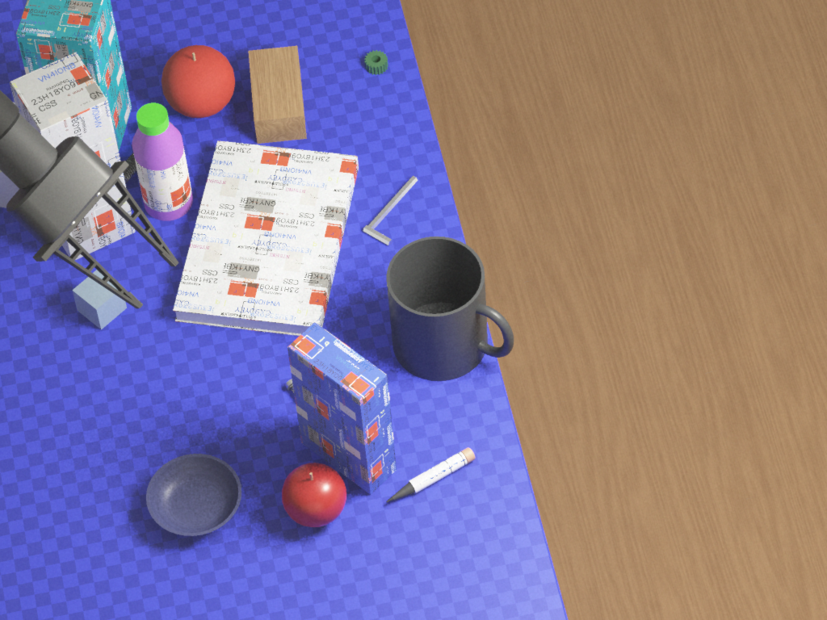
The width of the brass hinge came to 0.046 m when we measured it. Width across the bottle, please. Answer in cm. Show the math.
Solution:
Depth ≈ 293.0 cm
Endpoints: (136, 166), (185, 157)
Apparent size = √((185 - 136)² + (166 - 157)²) = 50 px
Focal length ≈ 3010 px
Physical size = depth · apparent size / focal length = 293.0 · 50 / 3010 = 4.9 cm
